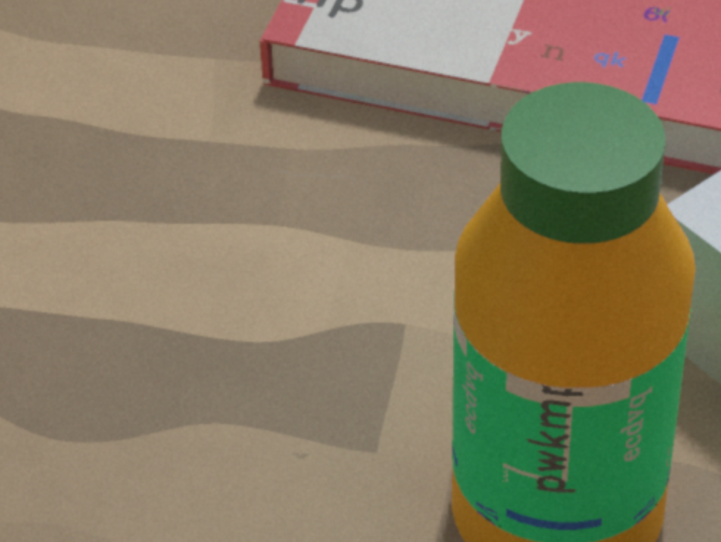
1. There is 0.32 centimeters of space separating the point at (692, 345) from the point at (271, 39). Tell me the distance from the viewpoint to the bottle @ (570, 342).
That's 41.2 centimeters.
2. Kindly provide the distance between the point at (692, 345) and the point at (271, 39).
That 0.32 centimeters doesn't fit this picture. I'd estimate 14 centimeters.
